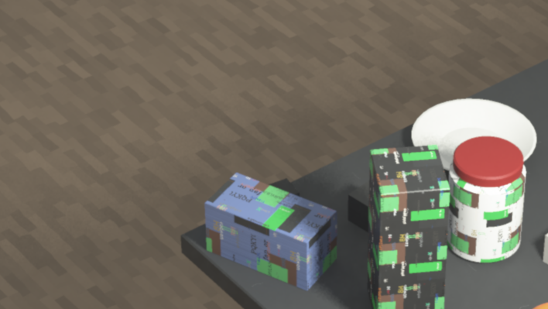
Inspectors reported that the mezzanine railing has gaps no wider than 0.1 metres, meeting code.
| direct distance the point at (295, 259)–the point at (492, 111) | 0.38 metres. |
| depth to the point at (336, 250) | 2.24 metres. |
